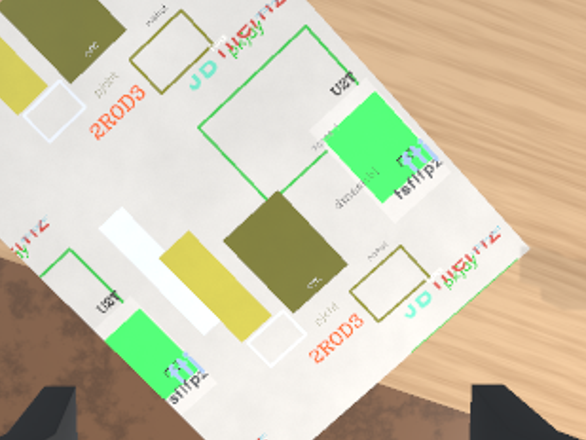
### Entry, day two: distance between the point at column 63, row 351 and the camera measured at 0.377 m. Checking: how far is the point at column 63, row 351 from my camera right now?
0.377 m

